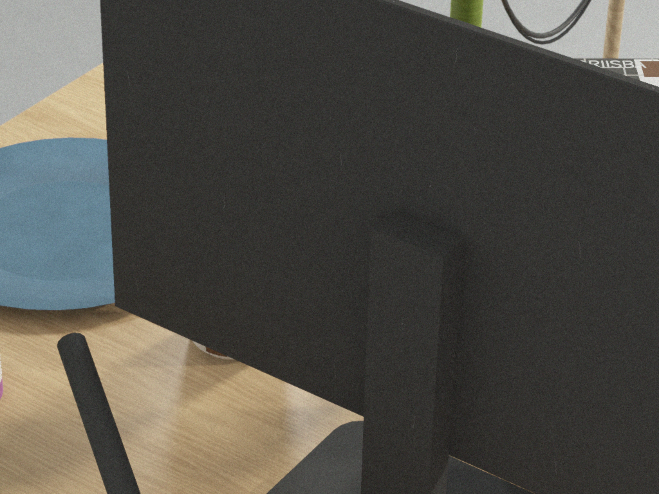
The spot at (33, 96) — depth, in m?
3.4 m.
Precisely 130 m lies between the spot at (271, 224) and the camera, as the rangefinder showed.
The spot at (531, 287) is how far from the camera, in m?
1.3 m.
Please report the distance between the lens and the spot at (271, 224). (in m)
About 1.4 m, going by the photo. Is 130 m a typo?
